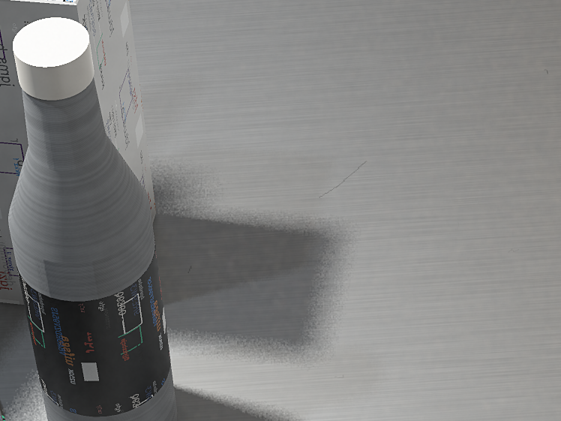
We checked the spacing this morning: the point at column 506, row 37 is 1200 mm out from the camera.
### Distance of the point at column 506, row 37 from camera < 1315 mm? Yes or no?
yes

